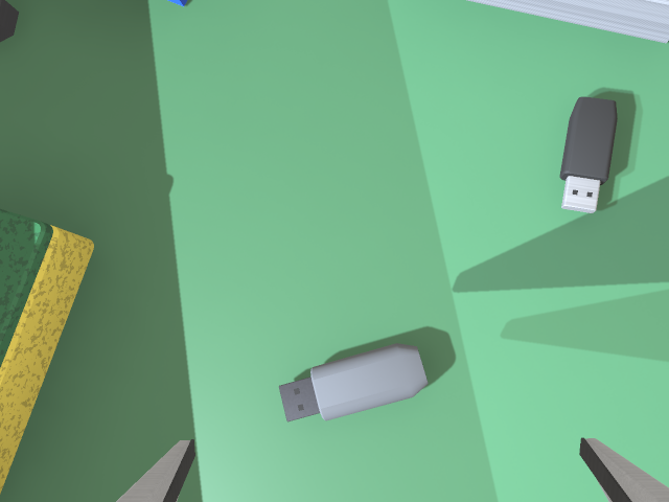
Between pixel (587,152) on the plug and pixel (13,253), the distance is 19.3 centimetres.
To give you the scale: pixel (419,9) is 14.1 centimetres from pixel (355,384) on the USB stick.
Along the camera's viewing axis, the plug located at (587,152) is 18.2 centimetres out.
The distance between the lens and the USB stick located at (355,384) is 17.8 centimetres.
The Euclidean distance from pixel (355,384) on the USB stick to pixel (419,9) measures 14.1 centimetres.
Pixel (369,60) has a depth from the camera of 21.1 centimetres.
